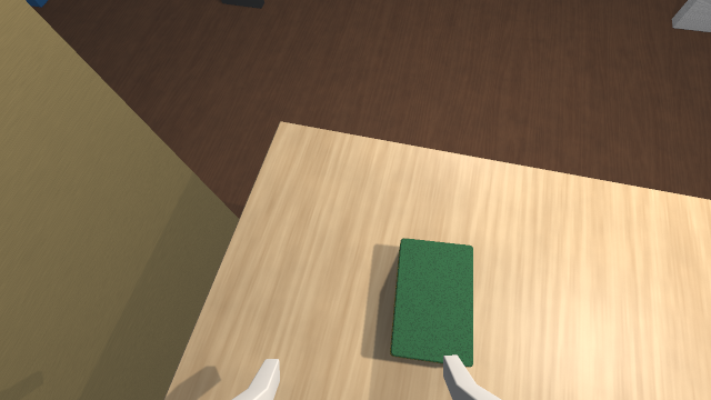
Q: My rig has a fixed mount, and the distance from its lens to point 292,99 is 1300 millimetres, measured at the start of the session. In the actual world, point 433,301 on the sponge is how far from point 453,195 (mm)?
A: 126
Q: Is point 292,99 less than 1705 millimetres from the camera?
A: Yes.
